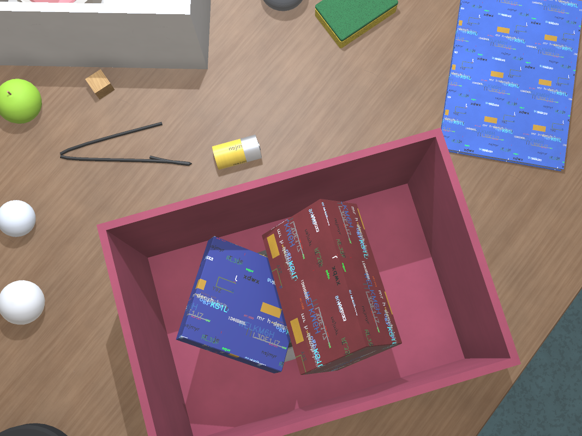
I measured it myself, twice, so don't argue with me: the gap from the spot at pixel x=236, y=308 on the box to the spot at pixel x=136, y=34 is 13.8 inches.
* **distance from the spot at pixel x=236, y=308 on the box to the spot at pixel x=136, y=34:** 13.8 inches
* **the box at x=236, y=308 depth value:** 31.8 inches
